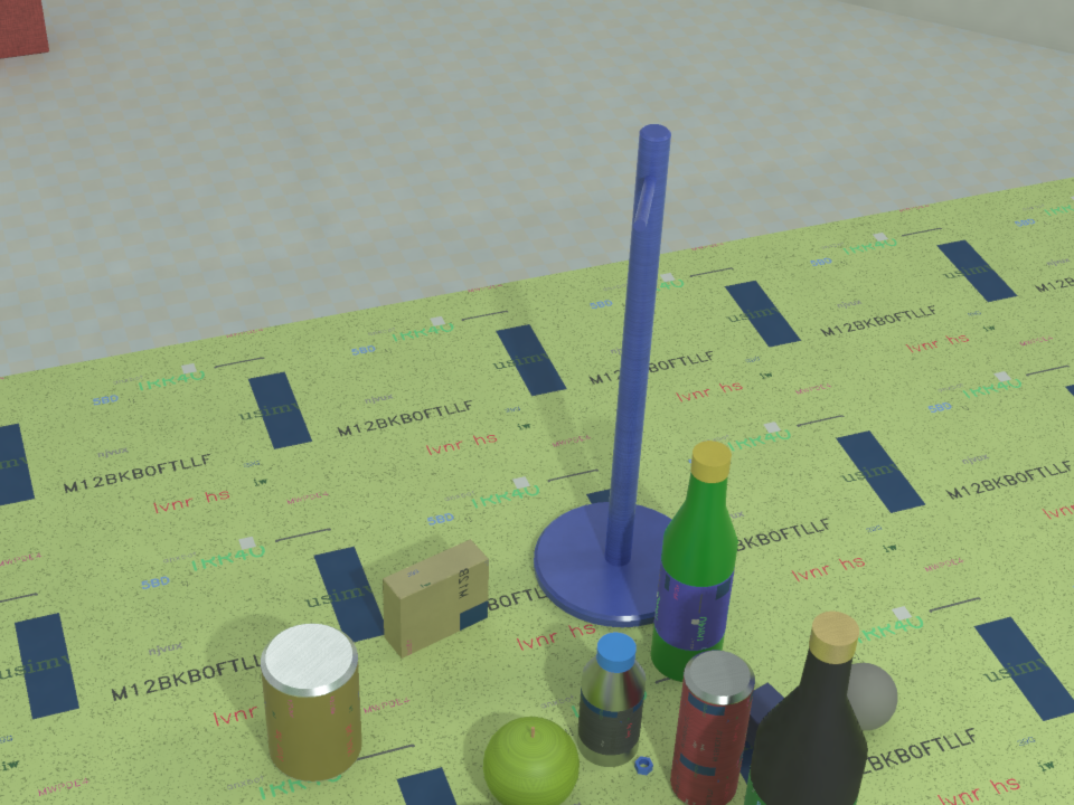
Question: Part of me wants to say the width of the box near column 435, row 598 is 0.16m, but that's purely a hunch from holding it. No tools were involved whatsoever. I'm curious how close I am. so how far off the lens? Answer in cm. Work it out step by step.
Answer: True size ≈ 9.7 cm
Endpoints: (383, 622), (488, 574)
Size in pixels = √((488 − 383)² + (622 − 574)²) = 115 px
Focal length ≈ 1770 px
Distance from the camera = focal length × true size / size in pixels = 1770 × 9.7 / 115 = 149.3 cm
